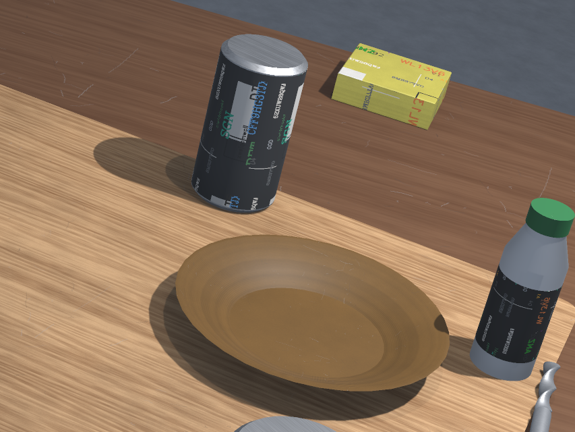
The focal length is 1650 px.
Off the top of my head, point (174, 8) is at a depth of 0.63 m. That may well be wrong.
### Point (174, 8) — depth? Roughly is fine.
It's about 1.59 m away.

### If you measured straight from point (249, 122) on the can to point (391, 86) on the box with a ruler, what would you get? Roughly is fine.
Somewhere around 0.29 m.

